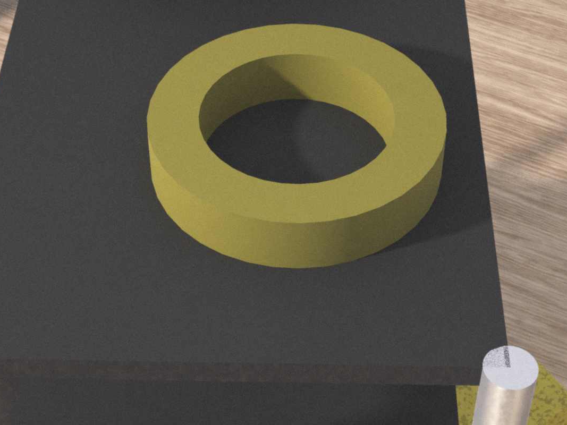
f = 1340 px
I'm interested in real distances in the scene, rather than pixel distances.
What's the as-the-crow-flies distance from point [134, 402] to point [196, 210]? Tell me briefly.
Looks like 0.156 m.
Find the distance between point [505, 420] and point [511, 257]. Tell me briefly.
0.779 m or so.
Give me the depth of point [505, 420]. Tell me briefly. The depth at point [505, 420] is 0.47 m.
Depth: 0.47 m.
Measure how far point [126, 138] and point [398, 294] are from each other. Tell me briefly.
0.135 m
